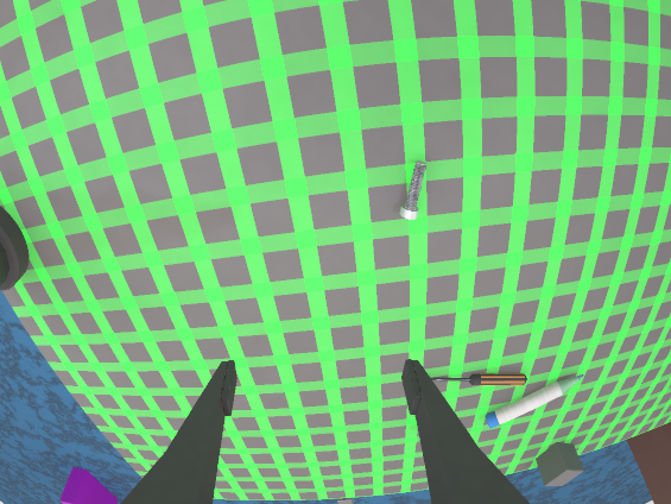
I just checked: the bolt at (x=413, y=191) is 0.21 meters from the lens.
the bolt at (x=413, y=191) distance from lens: 0.21 meters
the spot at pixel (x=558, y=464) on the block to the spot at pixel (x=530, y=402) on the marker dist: 0.14 meters
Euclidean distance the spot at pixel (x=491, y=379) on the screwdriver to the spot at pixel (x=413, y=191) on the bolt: 0.18 meters
